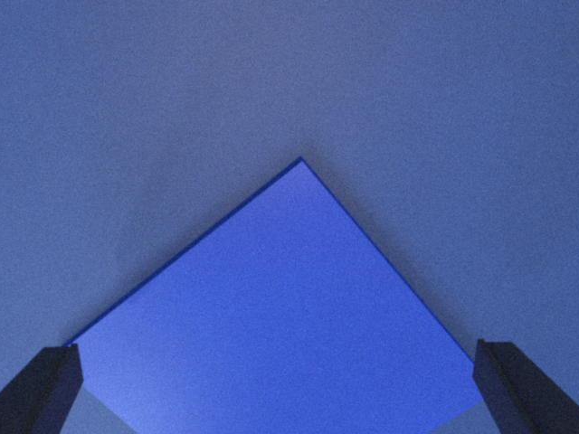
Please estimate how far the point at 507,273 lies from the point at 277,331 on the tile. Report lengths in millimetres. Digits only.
62
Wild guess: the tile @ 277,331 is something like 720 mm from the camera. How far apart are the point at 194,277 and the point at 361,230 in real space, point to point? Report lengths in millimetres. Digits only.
43
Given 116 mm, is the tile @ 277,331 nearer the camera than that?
no
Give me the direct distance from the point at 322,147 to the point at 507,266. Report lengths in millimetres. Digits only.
58
